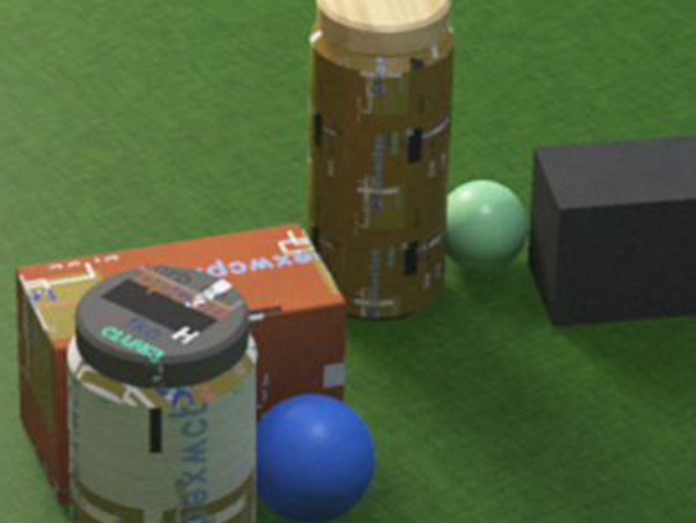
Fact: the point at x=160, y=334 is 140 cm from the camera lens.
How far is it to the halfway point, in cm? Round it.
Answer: That comes to 70 cm.
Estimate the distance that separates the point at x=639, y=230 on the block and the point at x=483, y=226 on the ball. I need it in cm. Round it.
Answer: 7 cm
